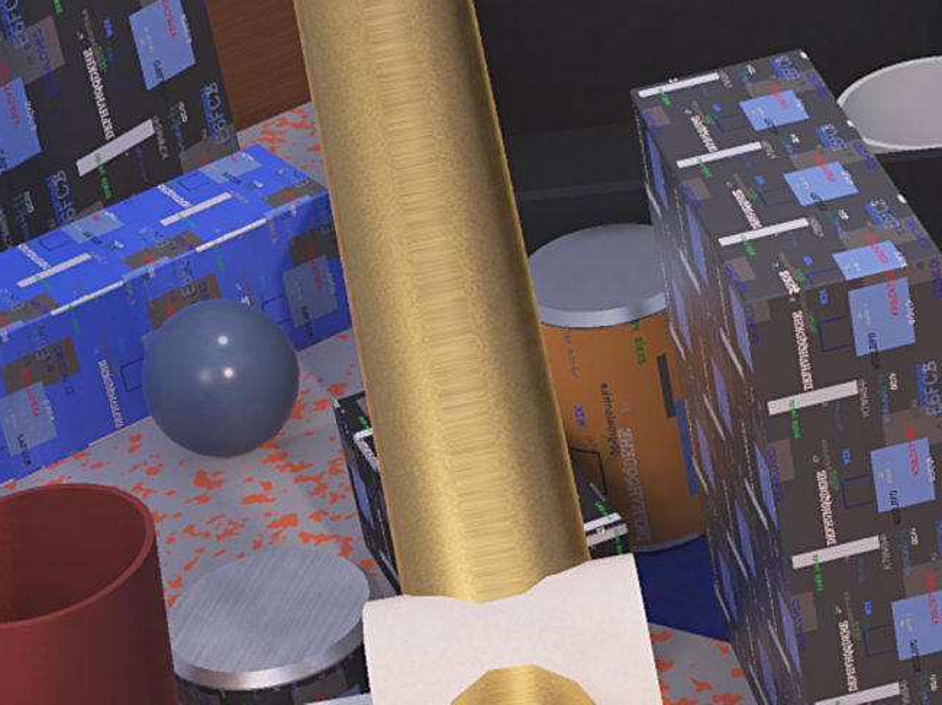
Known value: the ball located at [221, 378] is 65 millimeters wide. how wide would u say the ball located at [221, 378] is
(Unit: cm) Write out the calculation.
Physical span ≈ 6.5 cm (from the question)
Answer: 6.5 cm
